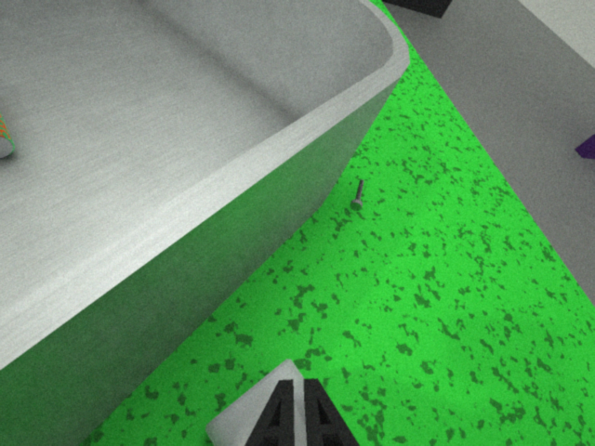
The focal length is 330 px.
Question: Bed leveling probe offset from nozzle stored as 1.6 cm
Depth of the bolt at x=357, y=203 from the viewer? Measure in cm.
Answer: 19.6 cm.

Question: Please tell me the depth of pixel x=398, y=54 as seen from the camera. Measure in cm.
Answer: 14.1 cm.

